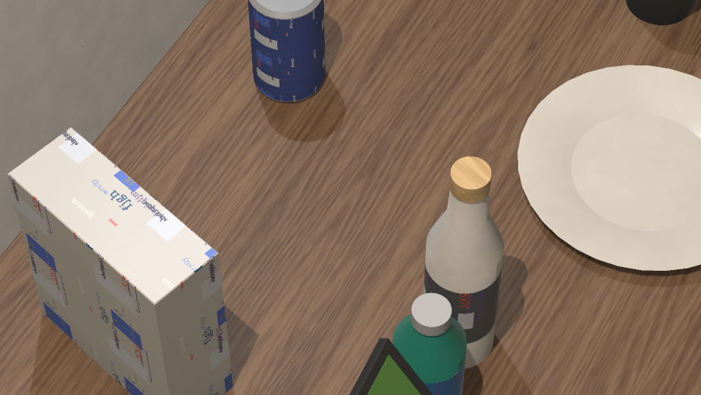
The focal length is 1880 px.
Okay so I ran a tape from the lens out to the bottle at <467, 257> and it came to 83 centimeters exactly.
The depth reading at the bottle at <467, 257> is 83 centimeters.
